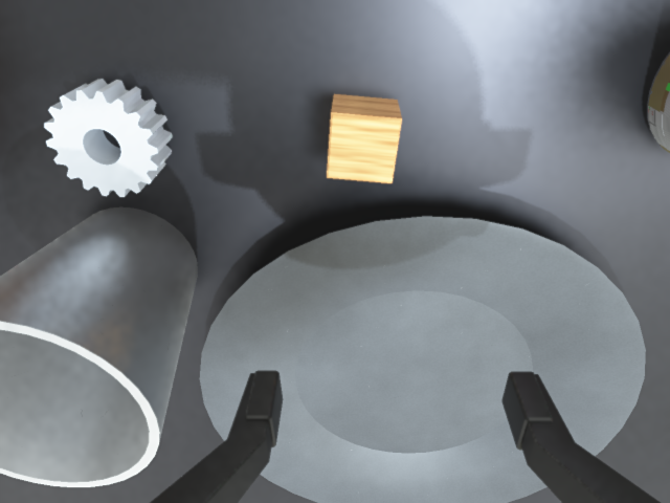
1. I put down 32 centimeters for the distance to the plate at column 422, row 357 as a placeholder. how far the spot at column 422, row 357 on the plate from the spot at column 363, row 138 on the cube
12.2 centimeters
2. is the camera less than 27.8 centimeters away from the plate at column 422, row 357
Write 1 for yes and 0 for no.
1
